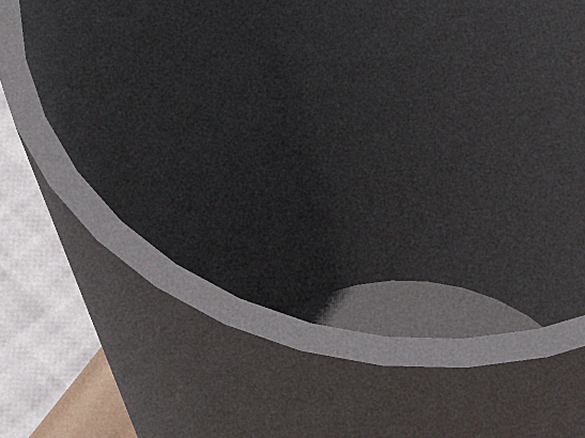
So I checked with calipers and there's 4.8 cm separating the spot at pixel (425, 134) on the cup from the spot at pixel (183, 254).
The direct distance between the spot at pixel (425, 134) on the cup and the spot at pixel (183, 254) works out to 4.8 cm.
